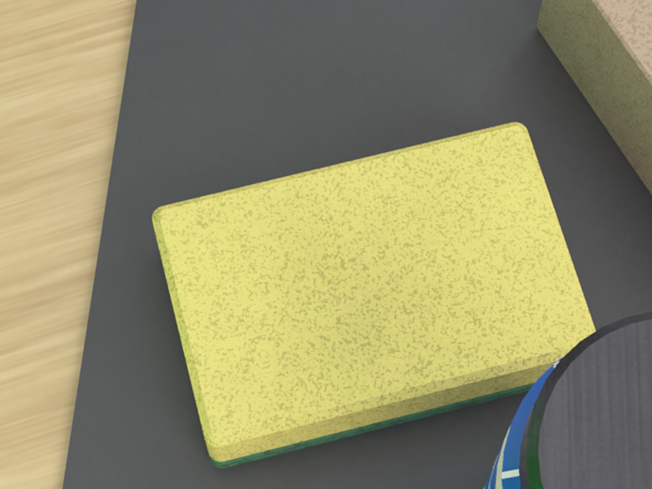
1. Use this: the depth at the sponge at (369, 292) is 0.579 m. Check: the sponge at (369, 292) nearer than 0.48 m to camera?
no
